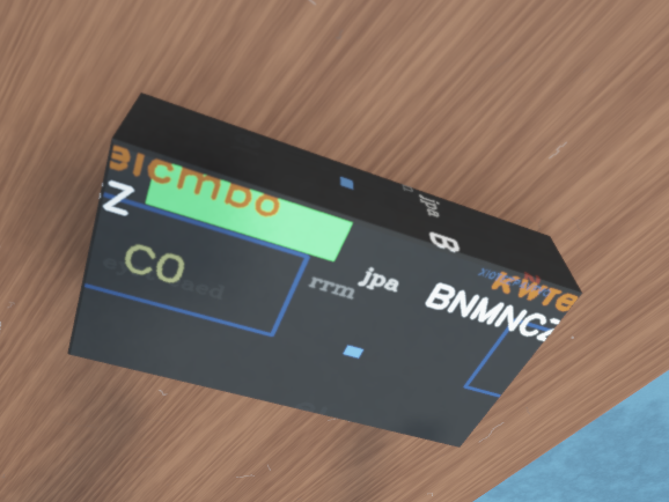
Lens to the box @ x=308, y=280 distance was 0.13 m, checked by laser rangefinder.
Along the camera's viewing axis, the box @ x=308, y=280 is 0.13 m out.
